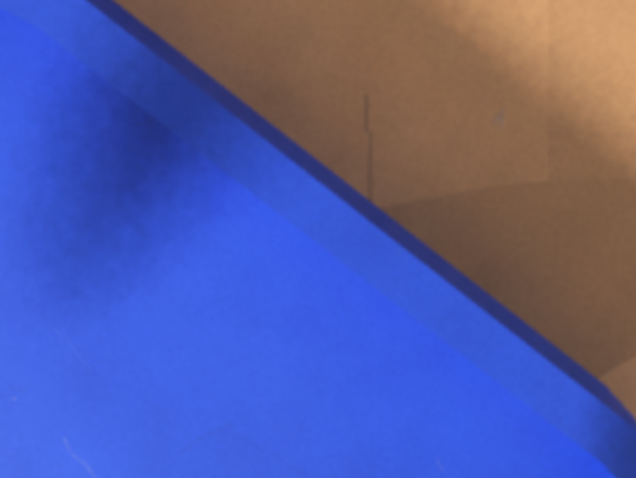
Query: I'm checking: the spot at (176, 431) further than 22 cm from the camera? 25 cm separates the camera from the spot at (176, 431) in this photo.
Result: Yep.
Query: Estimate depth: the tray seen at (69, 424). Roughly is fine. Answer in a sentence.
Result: The range from the camera to the tray seen at (69, 424) is 25 cm.
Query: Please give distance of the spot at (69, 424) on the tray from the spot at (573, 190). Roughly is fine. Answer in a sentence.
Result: The direct distance between the spot at (69, 424) on the tray and the spot at (573, 190) works out to 11 cm.
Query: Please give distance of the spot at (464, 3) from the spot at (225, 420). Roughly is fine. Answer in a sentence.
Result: Between the spot at (464, 3) and the spot at (225, 420), the distance is 10 cm.
